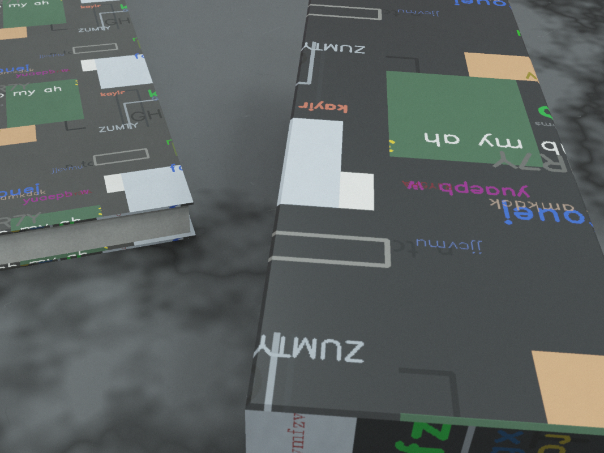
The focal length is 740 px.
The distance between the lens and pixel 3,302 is 23.7 centimetres.
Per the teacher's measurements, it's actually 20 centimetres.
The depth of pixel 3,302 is 20 centimetres.
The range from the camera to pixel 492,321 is 11.6 centimetres.
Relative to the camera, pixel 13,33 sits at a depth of 29.5 centimetres.
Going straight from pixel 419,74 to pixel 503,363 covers 9 centimetres.
